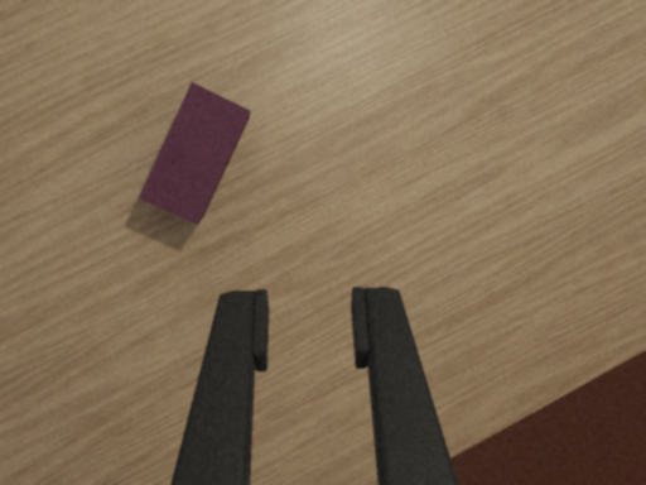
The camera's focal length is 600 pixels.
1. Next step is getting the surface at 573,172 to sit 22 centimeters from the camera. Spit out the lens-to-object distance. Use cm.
49.1 cm
